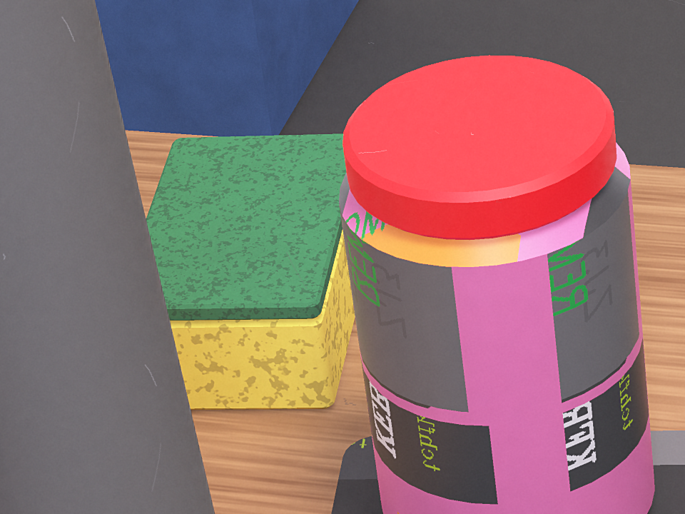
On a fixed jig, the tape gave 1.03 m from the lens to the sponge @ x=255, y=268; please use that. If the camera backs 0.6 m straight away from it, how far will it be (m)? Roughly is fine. 1.63 m
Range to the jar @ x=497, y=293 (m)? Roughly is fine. about 0.88 m
